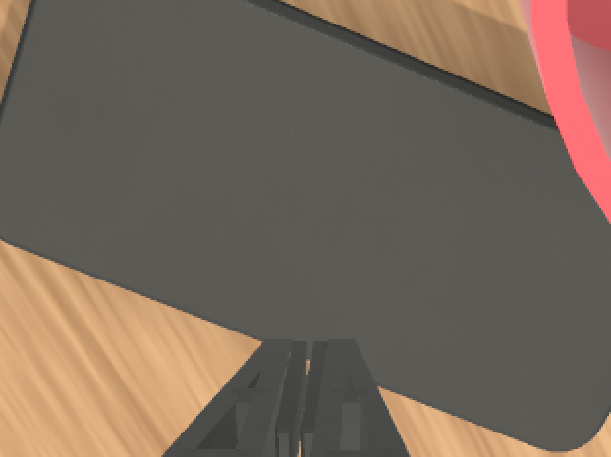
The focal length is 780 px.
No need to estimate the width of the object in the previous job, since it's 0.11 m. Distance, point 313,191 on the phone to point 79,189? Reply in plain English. approx 0.052 m
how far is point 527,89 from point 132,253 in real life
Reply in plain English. About 0.096 m, straight-line.
